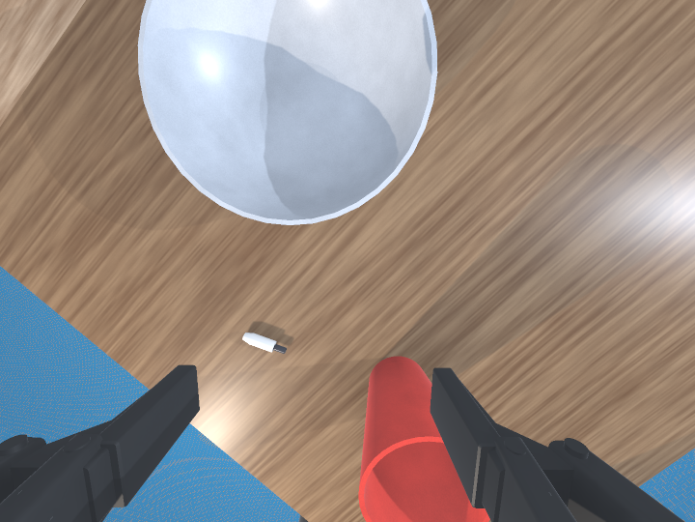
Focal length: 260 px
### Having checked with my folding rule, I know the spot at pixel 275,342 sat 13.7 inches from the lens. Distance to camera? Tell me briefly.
The spot at pixel 275,342 sits 13.7 inches from the camera.

